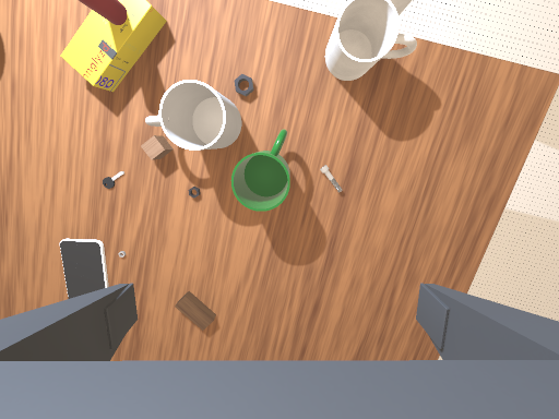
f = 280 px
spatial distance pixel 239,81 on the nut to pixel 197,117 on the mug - 3.3 inches
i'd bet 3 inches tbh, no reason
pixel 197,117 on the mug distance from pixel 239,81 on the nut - 3.3 inches
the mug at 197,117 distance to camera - 17.1 inches
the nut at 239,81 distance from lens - 16.3 inches
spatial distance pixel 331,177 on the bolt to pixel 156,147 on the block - 10.6 inches
